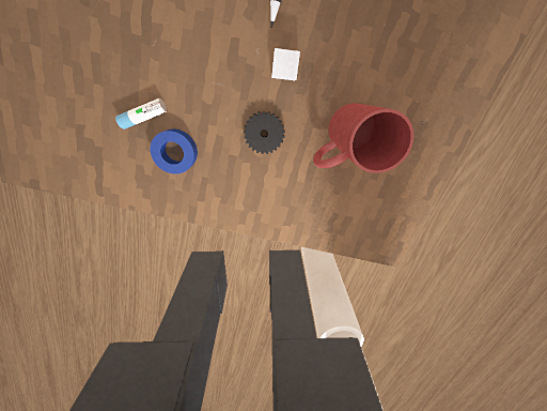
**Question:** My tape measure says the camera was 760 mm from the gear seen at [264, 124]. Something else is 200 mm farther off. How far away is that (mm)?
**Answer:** 960 mm

